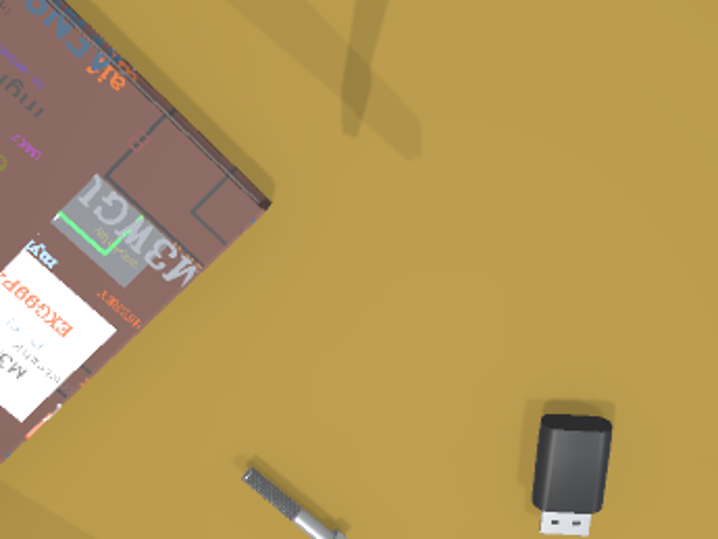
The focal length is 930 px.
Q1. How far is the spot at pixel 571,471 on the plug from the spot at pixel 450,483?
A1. 0.037 meters

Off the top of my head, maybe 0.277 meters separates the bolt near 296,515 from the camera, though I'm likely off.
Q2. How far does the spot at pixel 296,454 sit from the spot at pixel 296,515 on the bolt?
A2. 0.017 meters

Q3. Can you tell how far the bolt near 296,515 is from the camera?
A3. 0.273 meters

